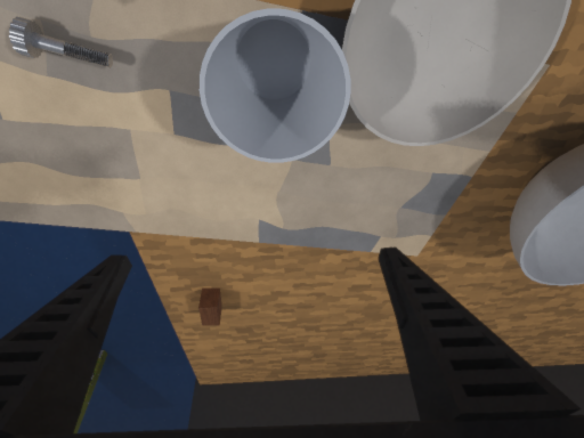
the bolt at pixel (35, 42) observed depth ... 21.3 cm
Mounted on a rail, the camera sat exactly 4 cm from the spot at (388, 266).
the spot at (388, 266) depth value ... 4 cm
